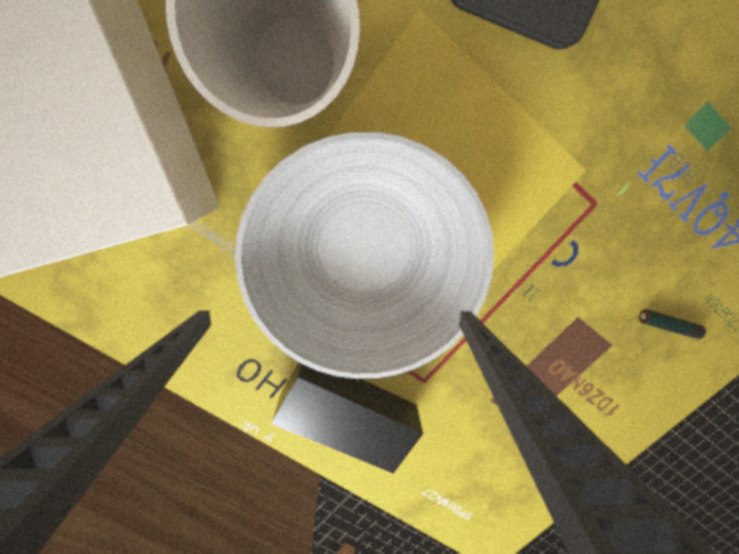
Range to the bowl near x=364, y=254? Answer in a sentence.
The depth of the bowl near x=364, y=254 is 0.247 meters.
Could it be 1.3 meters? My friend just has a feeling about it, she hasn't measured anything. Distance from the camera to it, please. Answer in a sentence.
Along the camera's viewing axis, the bowl near x=364, y=254 is 0.247 meters out.
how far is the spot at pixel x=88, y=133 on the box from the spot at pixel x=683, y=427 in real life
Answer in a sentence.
The straight-line distance between the spot at pixel x=88, y=133 on the box and the spot at pixel x=683, y=427 is 1.732 meters.
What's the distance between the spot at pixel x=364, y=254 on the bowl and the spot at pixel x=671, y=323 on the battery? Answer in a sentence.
The distance from the spot at pixel x=364, y=254 on the bowl to the spot at pixel x=671, y=323 on the battery is 0.212 meters.
